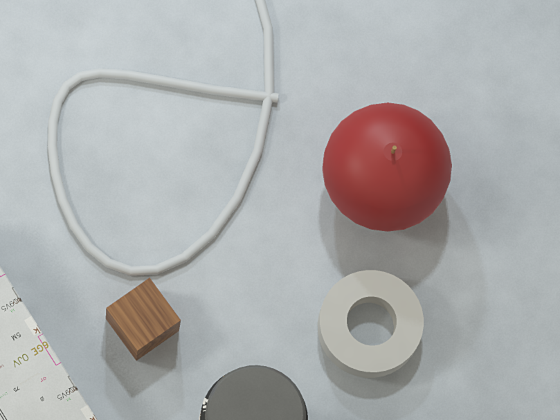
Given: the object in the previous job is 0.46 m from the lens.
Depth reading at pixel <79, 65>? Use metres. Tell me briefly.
The depth of pixel <79, 65> is 2.02 m.
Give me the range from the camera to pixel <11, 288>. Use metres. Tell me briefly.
Pixel <11, 288> sits 1.91 m from the camera.
